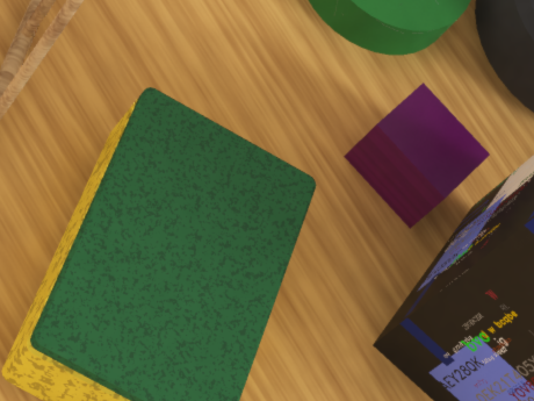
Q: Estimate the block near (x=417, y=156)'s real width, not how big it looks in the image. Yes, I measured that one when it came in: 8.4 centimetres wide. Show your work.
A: Actual size = 8.4 cm, as given
So the width is 8.4 cm.
